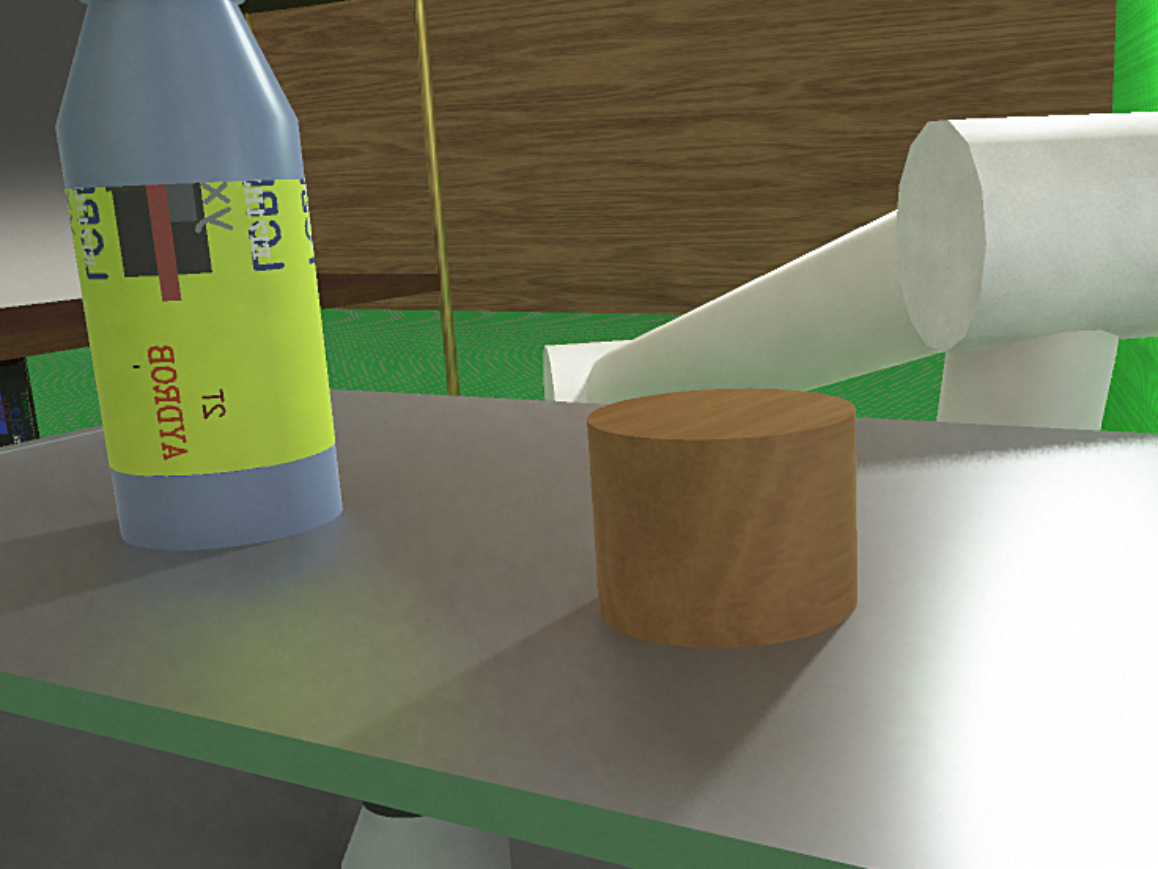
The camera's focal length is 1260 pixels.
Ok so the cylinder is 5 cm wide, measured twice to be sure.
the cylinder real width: 5 cm
